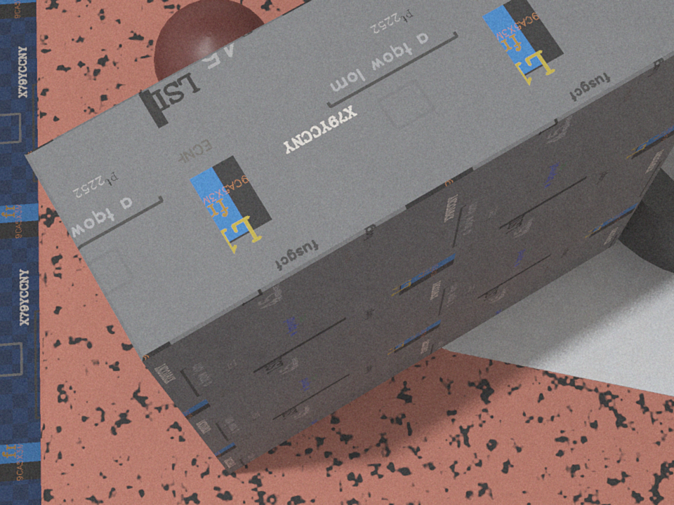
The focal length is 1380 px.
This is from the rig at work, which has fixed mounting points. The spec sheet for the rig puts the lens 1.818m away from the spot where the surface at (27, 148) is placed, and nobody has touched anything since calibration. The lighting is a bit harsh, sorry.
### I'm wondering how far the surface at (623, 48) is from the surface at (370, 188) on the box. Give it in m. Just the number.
0.082

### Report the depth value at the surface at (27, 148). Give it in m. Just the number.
1.818

